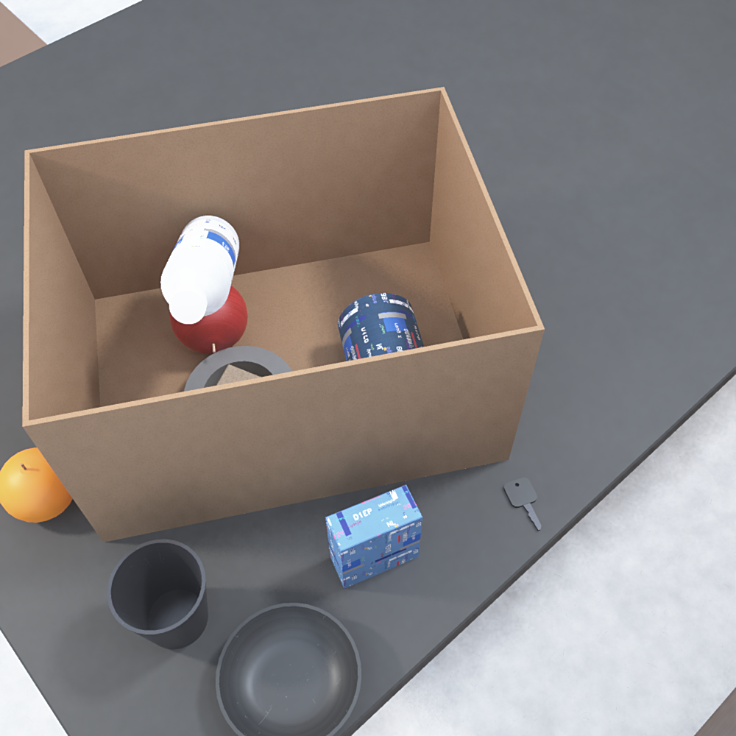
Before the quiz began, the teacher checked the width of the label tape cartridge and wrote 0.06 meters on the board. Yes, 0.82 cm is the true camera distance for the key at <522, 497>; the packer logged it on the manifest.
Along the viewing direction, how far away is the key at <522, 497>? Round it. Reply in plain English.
I think there's been a mix-up: it looks like 0.82 meters, not 0.82 cm.
